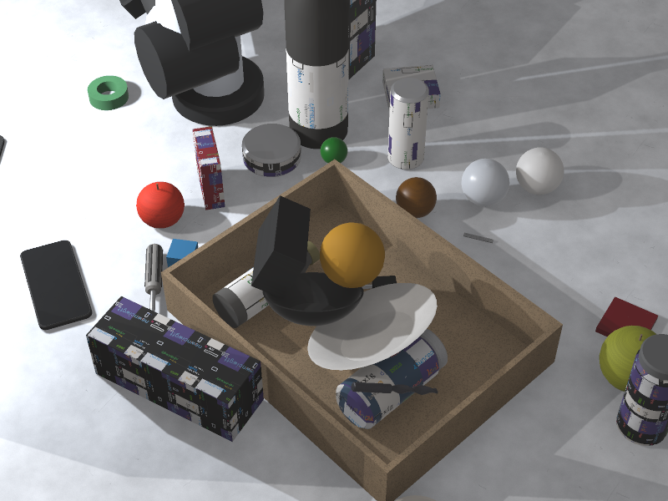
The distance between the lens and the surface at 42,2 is 6.5 feet.
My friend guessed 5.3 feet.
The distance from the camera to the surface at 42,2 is 6.5 feet.
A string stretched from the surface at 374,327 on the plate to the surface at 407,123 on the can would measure 1.1 feet.
